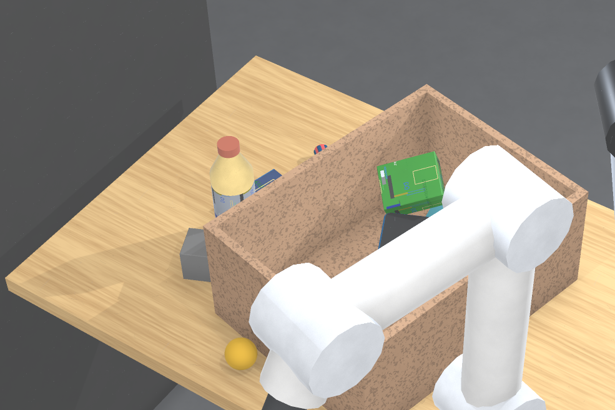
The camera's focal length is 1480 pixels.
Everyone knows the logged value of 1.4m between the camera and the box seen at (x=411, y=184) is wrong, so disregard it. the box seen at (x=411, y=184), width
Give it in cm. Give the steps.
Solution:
Distance from the camera: about 200.1 cm
Edges: (381, 192), (442, 177)
Size in the image = sqrt((442 - 381)^2 + (192 - 177)^2) = 63 px
Physical size = distance from the camera * size in the image / focal length = 200.1 * 63 / 1480 = 8.5 cm
